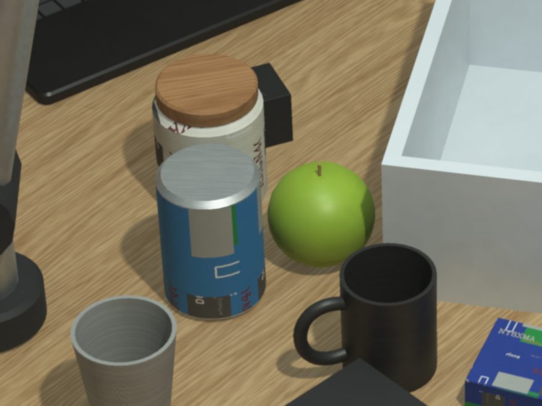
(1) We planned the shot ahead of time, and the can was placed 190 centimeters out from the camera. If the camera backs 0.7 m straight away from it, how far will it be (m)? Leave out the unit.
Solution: 2.6
